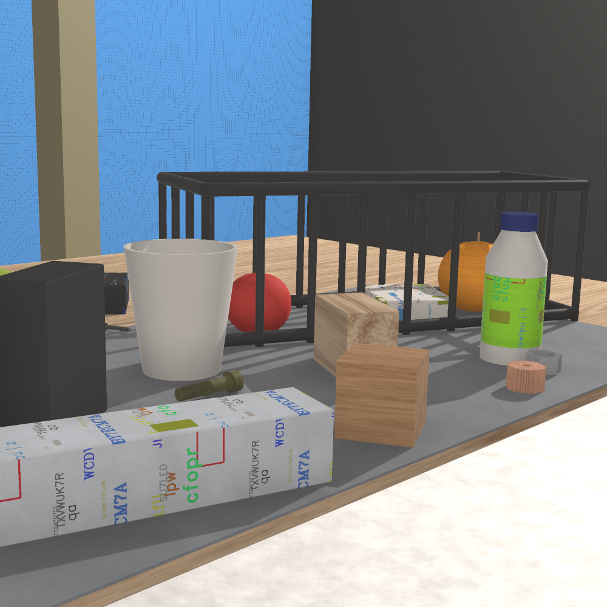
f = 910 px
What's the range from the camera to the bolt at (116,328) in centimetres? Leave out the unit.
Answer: 82.8
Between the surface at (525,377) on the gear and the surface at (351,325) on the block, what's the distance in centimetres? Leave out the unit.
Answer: 13.3
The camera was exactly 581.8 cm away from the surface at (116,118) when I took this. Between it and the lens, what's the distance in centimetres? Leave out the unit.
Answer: 581.8
